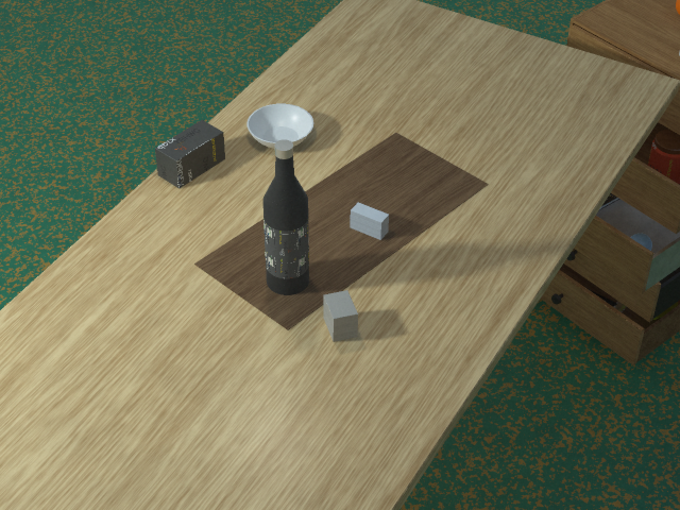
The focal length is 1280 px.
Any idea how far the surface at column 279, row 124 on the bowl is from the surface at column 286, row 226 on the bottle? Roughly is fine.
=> 0.5 m
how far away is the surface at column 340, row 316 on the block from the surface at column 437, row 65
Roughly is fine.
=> 0.9 m
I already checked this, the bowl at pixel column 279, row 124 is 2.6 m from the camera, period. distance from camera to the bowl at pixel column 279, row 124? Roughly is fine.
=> 2.6 m
